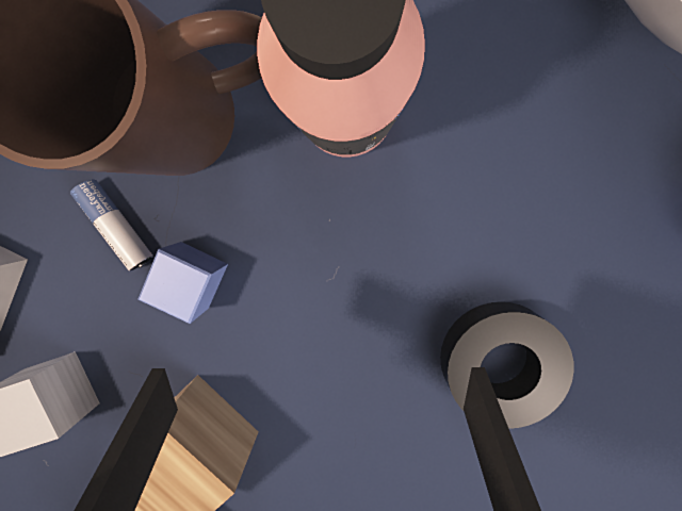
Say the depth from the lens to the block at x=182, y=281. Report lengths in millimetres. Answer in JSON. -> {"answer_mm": 201}
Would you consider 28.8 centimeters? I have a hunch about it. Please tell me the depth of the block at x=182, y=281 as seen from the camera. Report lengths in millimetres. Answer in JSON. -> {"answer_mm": 201}
